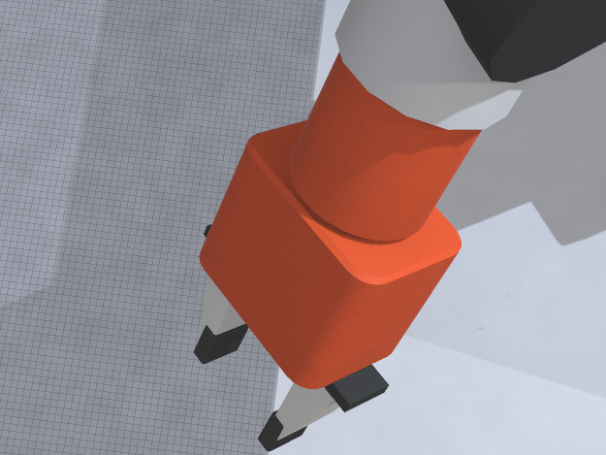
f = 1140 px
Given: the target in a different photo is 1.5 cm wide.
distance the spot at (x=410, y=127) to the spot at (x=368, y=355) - 10.9 cm
